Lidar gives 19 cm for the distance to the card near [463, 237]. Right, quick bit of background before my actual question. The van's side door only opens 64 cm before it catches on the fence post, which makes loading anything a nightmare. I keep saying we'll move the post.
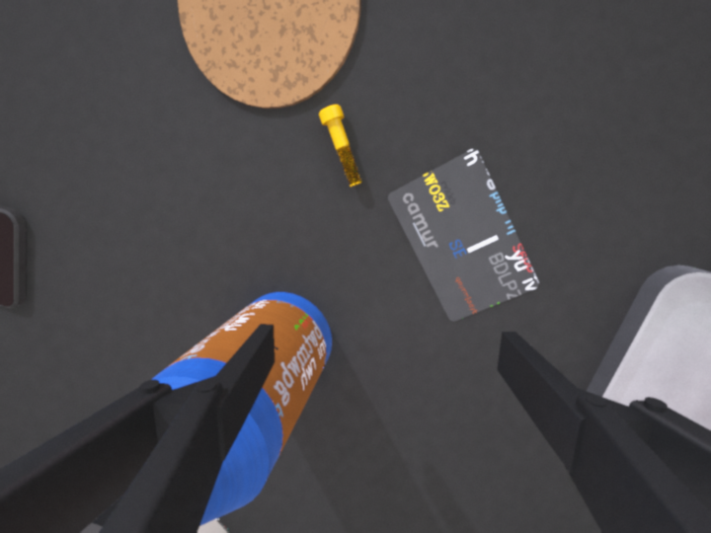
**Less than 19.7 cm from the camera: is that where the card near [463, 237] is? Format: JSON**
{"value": true}

